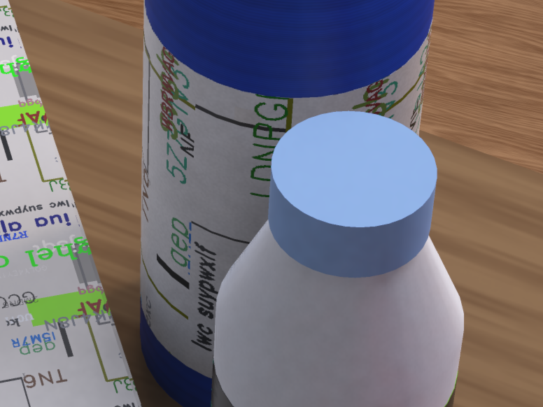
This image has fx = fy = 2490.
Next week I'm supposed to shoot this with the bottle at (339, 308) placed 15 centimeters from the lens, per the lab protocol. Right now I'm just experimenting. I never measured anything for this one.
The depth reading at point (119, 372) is 54 centimeters.
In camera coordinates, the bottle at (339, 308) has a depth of 45 centimeters.
